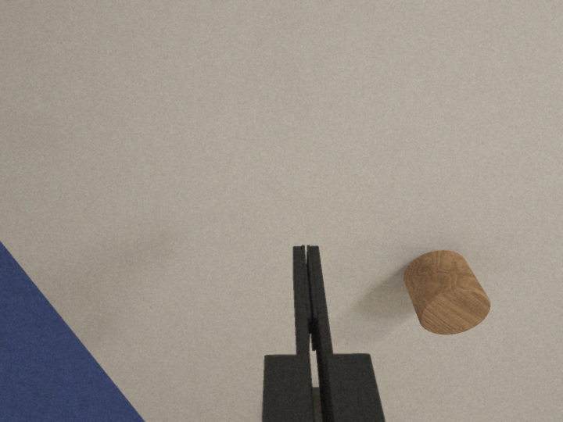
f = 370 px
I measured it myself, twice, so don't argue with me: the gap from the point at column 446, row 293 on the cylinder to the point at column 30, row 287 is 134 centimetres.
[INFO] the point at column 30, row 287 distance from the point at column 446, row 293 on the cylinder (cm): 134
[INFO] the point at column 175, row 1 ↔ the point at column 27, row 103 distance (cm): 10
